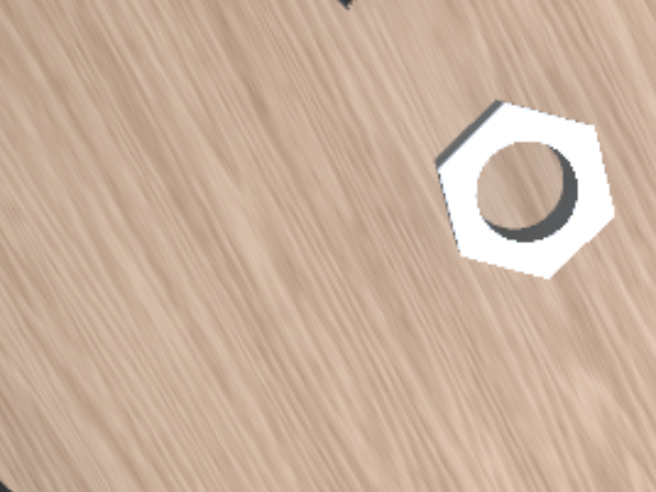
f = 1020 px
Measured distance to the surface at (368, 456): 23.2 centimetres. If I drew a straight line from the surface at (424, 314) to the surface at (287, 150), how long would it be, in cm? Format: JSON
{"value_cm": 4.7}
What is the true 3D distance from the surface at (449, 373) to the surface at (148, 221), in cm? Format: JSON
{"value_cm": 7.5}
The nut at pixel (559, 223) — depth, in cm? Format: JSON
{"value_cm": 20.7}
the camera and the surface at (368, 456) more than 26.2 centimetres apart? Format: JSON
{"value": false}
